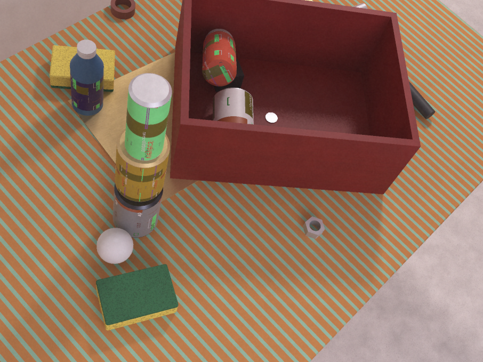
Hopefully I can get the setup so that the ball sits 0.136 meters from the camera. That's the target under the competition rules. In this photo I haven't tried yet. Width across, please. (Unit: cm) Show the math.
Depth ≈ 103.1 cm
Opposite edges: (96, 245), (133, 245)
Size in pixels = 133 - 96 = 37 px
Focal length ≈ 660 px
Real size = depth * size in pixels / focal length = 103.1 * 37 / 660 = 5.8 cm
